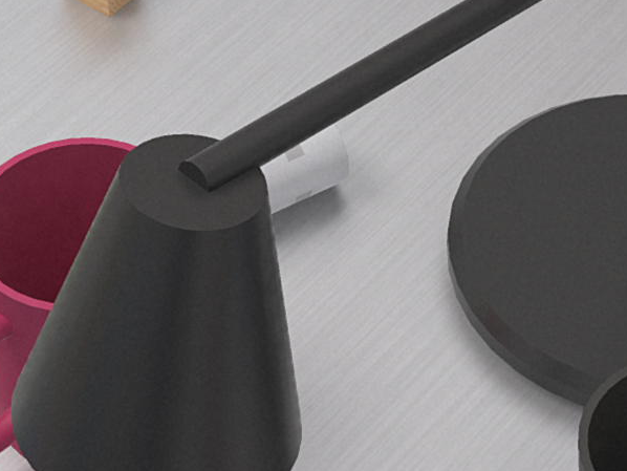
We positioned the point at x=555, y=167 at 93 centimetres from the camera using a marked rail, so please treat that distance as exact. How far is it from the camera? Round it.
93 centimetres
